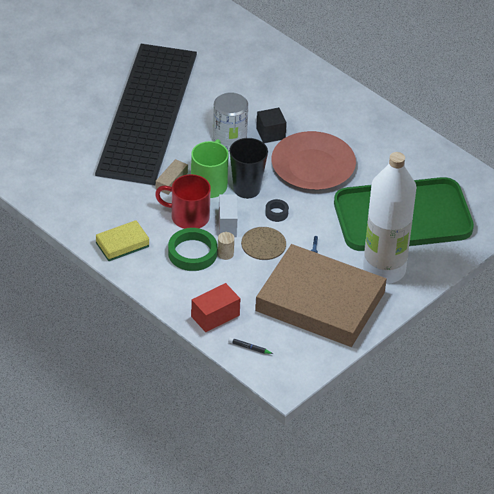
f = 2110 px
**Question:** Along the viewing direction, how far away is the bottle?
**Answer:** 415 centimeters

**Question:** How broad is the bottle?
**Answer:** 9 centimeters

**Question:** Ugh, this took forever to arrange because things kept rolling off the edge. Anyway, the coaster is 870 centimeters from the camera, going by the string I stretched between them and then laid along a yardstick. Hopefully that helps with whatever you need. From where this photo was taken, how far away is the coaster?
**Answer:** 870 centimeters

